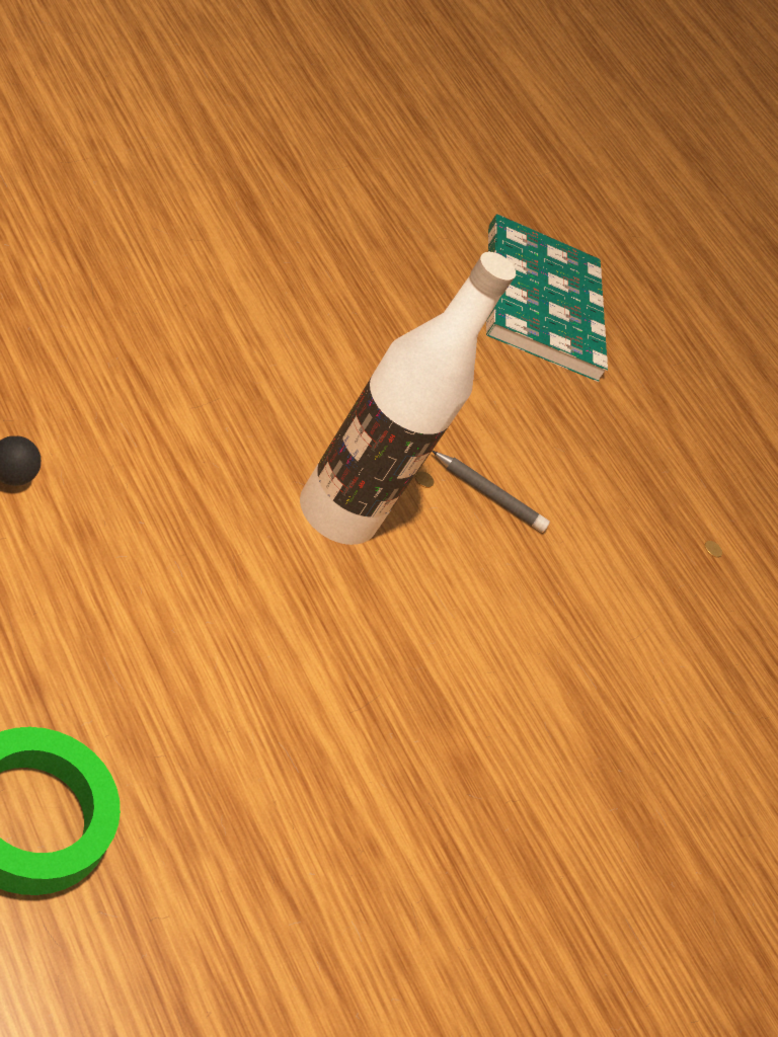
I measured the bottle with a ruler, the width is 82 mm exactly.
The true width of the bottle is 82 mm.
